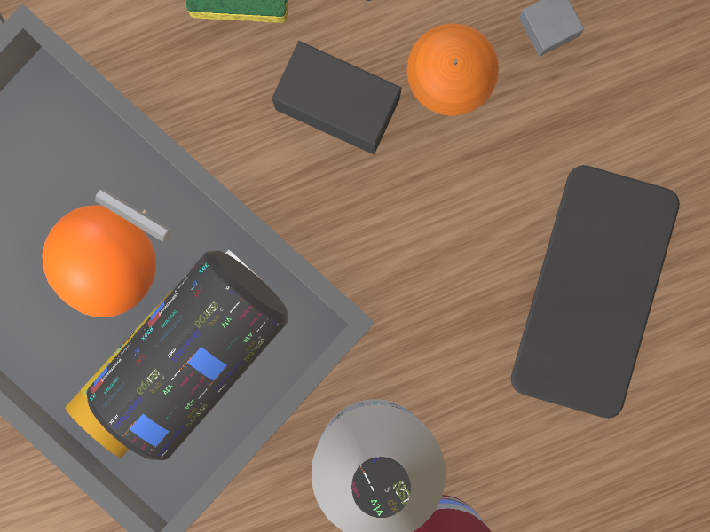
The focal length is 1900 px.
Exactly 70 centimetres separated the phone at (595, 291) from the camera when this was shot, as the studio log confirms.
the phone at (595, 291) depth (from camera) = 70 centimetres
